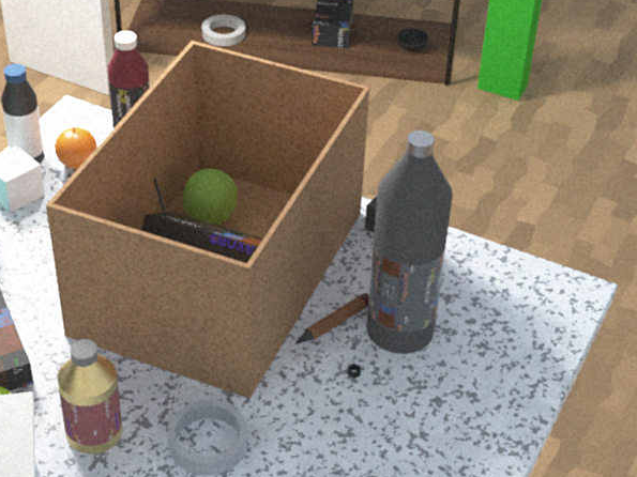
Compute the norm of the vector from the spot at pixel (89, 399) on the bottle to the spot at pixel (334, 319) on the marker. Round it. 0.4 m.
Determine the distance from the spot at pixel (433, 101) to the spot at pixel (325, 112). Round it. 1.5 m.
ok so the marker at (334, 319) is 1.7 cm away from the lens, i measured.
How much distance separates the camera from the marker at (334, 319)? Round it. It looks closer to 1.7 m, so I'd double-check that 1.7 cm.
